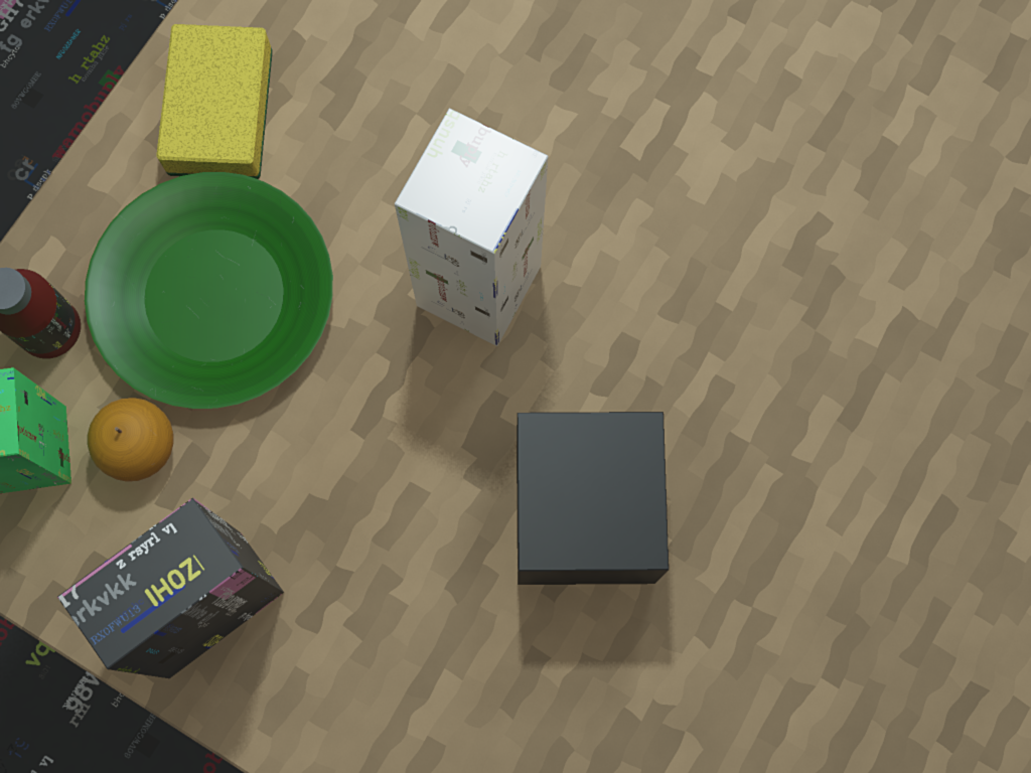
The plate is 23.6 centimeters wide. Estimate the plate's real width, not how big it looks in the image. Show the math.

True span = 23.6 cm, as given
There's nothing to calculate: the width is 23.6 cm.
